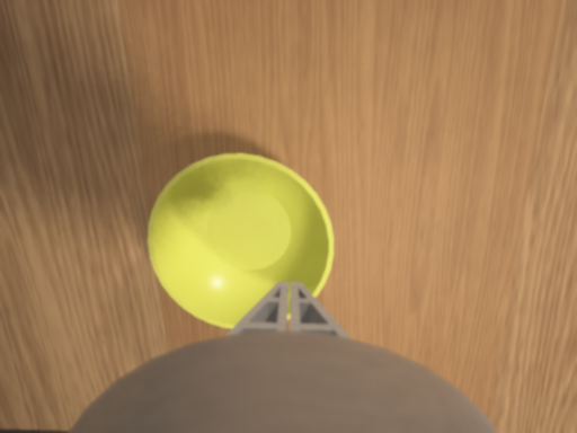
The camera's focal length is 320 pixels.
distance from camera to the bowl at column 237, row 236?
23.6 centimeters
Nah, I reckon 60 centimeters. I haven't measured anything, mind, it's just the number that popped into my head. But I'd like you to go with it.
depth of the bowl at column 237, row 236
23.6 centimeters
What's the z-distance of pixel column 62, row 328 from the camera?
26.6 centimeters
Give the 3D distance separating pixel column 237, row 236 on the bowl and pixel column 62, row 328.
17.2 centimeters
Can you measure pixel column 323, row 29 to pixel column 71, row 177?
20.4 centimeters
